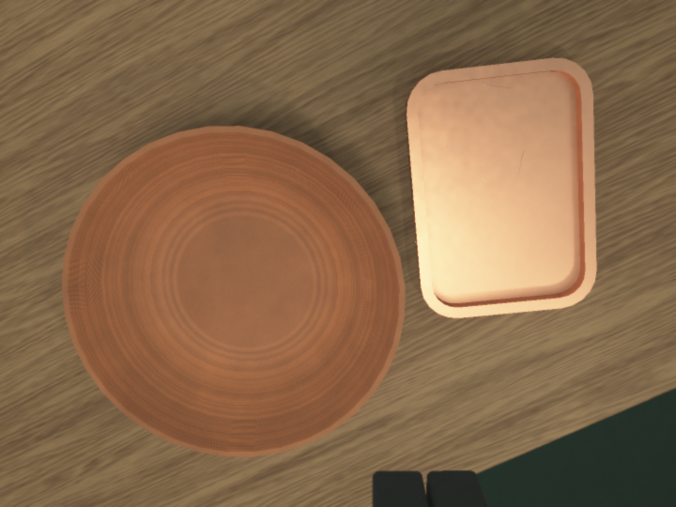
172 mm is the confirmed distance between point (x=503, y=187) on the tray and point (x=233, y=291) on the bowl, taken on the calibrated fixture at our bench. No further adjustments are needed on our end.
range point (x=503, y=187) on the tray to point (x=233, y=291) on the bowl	172 mm
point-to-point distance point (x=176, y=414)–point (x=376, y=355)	124 mm
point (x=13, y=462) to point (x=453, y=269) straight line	315 mm
